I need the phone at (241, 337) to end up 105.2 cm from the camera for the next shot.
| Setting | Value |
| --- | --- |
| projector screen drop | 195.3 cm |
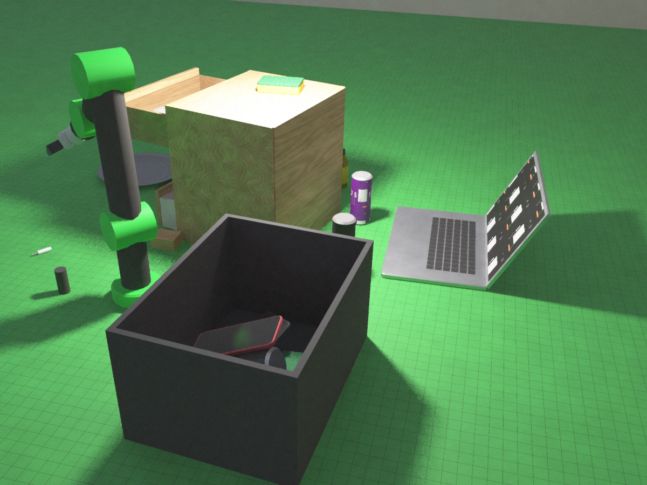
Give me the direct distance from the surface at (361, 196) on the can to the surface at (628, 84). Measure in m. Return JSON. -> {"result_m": 1.861}
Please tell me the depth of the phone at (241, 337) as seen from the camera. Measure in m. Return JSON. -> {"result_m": 1.05}
